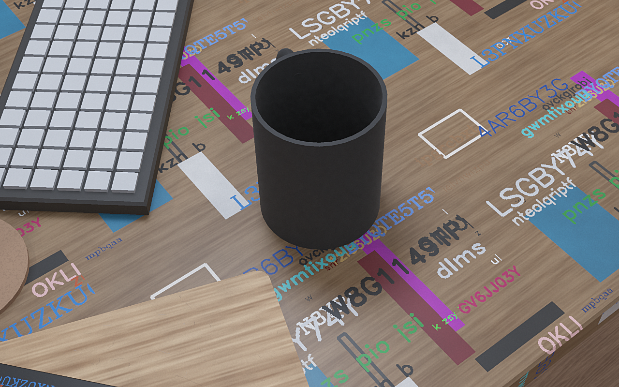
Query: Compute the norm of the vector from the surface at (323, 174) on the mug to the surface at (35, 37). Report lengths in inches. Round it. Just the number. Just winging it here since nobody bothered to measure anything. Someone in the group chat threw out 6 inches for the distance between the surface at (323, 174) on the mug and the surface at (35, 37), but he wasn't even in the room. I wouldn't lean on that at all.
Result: 12
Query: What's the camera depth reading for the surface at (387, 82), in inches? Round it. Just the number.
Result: 28
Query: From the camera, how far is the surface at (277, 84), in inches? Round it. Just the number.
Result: 23
